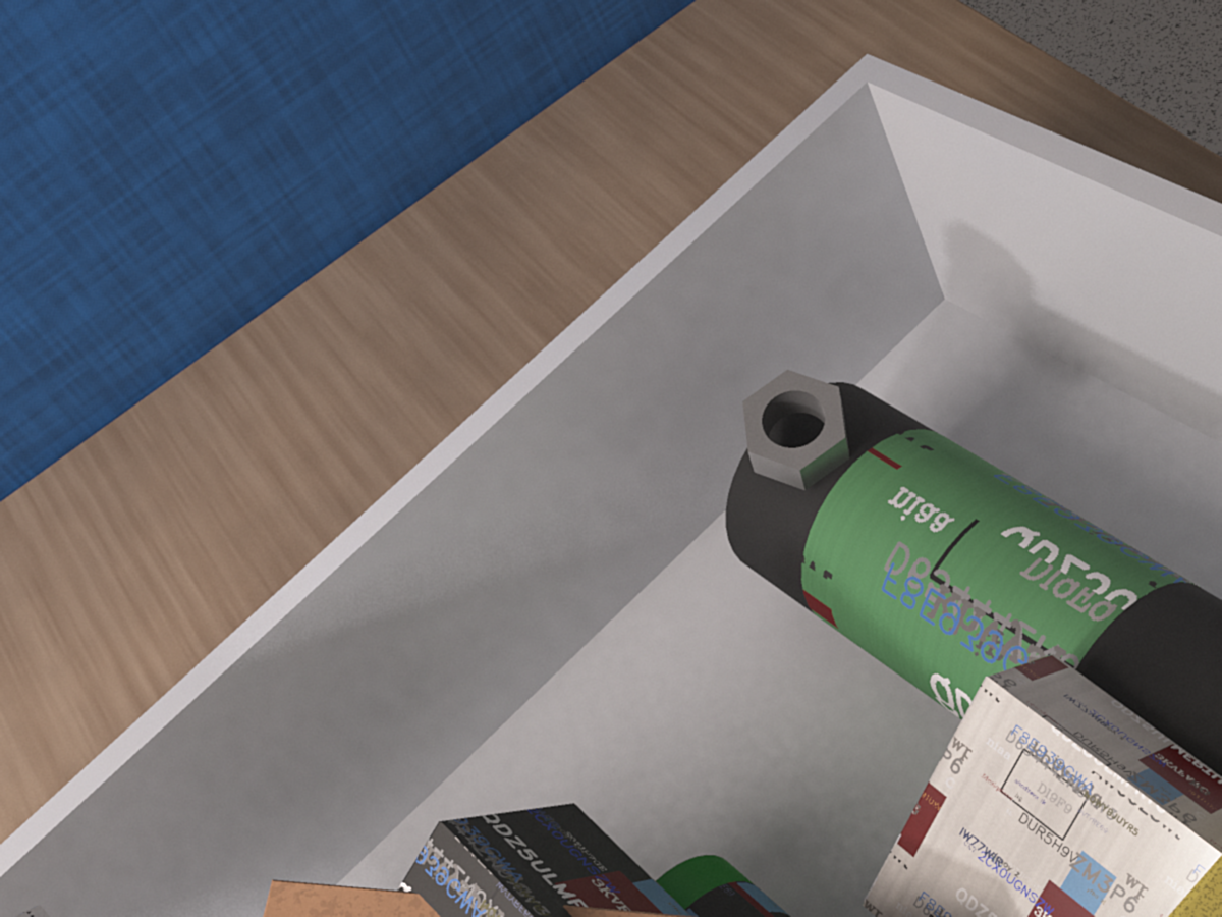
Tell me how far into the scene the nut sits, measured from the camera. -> 66.5 cm
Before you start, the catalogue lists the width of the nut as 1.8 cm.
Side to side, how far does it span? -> 1.8 cm
